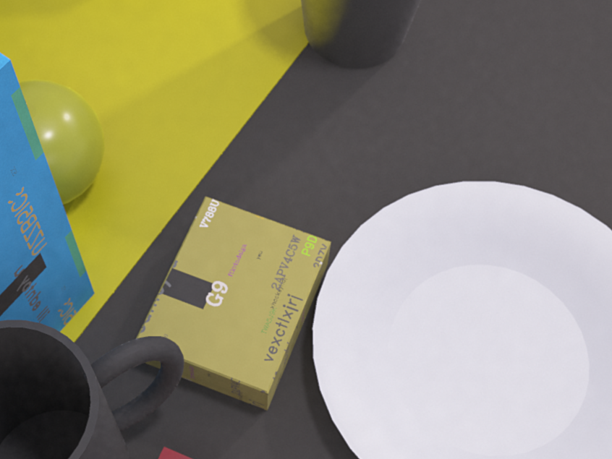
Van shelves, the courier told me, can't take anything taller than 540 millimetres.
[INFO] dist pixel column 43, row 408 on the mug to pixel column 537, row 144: 290 millimetres.
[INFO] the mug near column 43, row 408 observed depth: 470 millimetres.
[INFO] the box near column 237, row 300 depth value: 479 millimetres.
